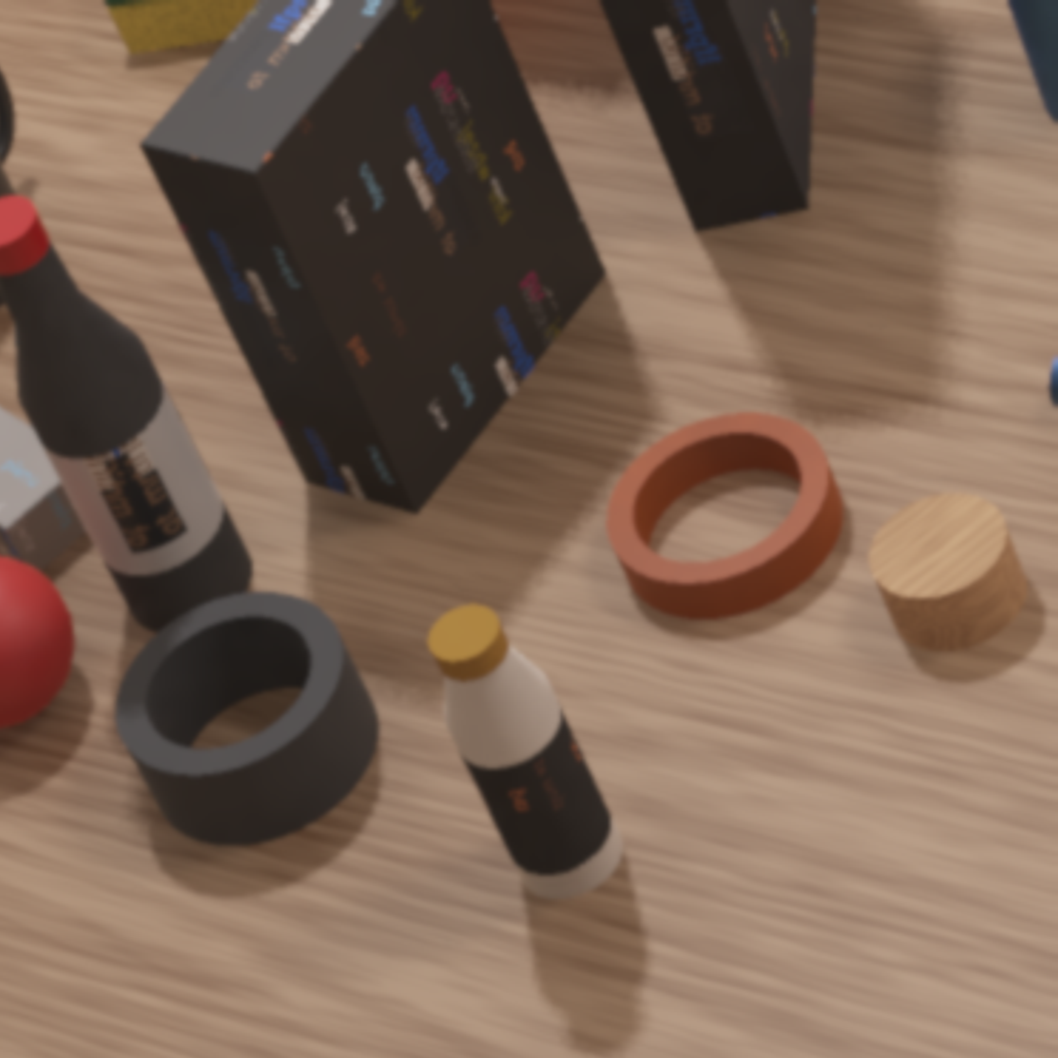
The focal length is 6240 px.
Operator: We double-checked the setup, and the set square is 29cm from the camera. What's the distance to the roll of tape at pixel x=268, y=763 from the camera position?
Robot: 264cm
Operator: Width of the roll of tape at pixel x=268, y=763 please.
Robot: 10cm
